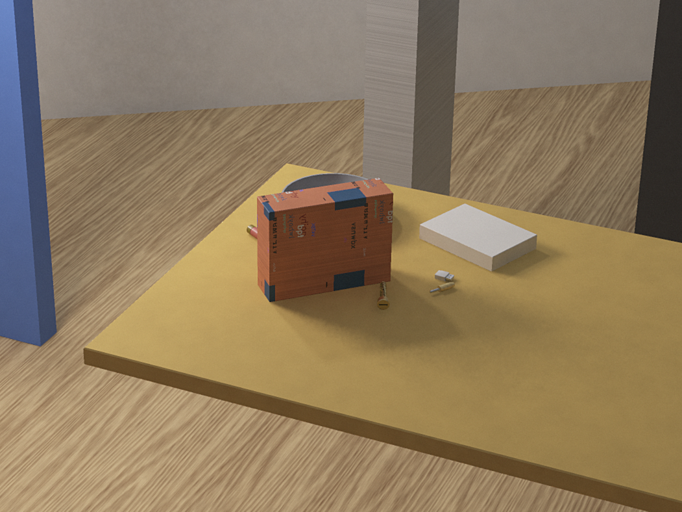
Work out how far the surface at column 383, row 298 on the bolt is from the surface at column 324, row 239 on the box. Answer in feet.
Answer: 0.4 feet
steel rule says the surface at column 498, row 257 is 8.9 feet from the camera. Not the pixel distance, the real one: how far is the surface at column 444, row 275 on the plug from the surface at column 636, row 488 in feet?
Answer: 1.9 feet
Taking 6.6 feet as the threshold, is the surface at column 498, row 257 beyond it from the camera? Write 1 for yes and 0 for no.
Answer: 1
